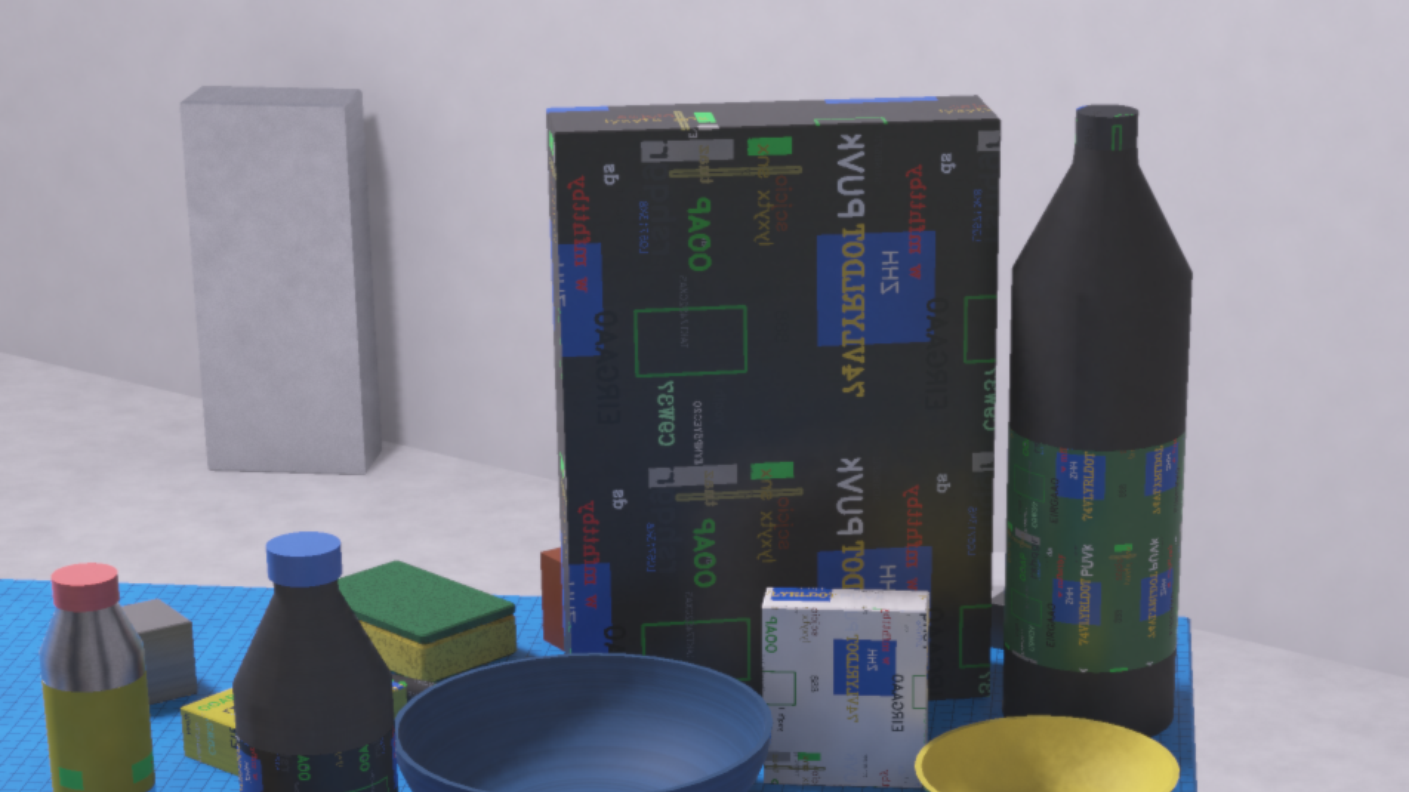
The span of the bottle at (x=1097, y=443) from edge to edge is 9 cm.
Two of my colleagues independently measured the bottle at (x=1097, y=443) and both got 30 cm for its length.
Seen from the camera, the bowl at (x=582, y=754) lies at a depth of 153 cm.
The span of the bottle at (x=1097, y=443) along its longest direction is 30 cm.
